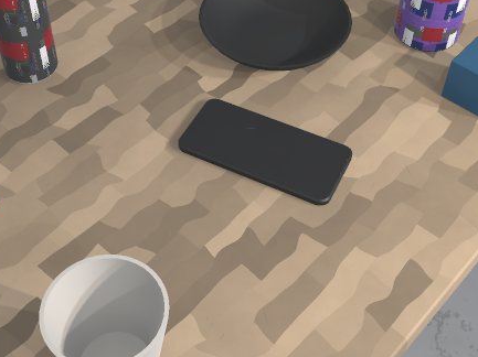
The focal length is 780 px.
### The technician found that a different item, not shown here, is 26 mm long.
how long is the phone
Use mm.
146 mm

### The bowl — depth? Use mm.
824 mm

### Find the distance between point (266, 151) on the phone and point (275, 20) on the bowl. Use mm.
189 mm

